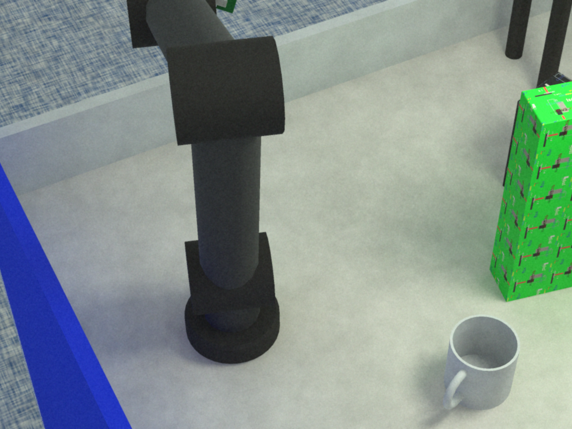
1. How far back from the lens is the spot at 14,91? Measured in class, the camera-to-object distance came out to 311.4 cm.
311.4 cm.
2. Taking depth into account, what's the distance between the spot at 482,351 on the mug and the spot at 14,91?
182.8 cm.
